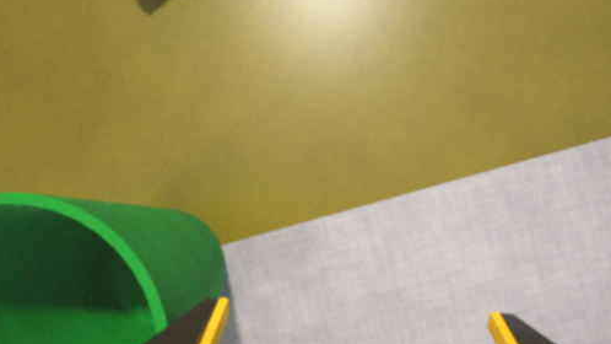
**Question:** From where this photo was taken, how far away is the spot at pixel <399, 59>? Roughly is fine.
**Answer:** around 17 centimeters

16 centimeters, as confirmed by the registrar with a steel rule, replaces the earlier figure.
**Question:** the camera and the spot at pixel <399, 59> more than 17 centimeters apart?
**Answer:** no

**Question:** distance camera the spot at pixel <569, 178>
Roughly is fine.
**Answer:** around 15 centimeters

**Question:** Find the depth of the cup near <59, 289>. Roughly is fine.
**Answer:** around 14 centimeters

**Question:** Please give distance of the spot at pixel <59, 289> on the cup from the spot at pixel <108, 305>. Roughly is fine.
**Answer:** around 2 centimeters

